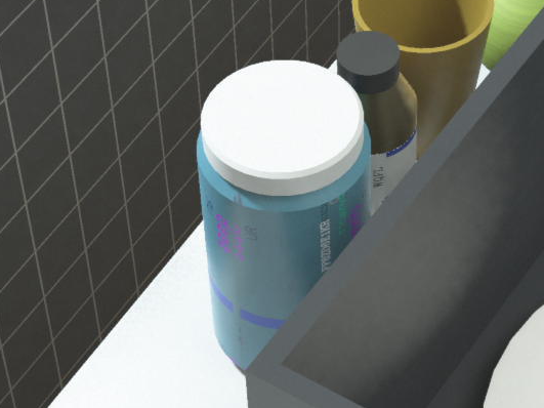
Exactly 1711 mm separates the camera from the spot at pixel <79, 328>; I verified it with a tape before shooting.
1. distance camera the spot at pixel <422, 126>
1043 mm
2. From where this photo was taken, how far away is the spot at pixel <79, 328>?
1711 mm
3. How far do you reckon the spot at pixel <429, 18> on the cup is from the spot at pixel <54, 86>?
513 mm
